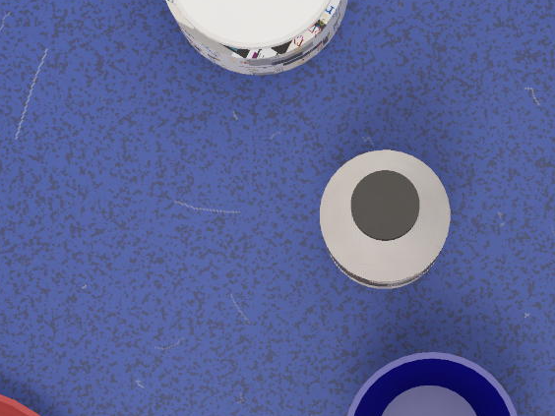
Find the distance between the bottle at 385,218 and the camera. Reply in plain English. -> 1.54 meters or so.
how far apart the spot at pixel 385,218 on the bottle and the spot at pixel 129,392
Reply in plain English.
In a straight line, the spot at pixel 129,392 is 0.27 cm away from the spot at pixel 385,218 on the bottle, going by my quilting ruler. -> About 0.27 meters, going by the photo. Is 0.27 cm a typo?
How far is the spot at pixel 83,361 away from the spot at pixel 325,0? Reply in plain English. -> About 0.24 meters, straight-line.
